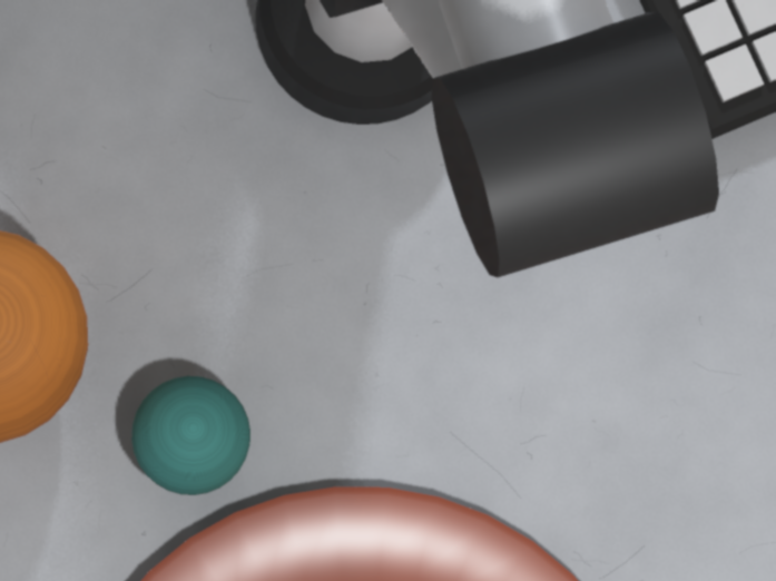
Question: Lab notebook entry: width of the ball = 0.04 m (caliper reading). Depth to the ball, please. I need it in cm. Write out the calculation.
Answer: Real span: about 4.0 cm (as stated)
Edge pixels: (131, 435), (249, 435)
Span in the image = 249 - 131 = 118 px
Focal length: about 4080 px
Distance from the camera = focal length * real span / span in the image = 4080 * 4.0 / 118 = 138.3 cm
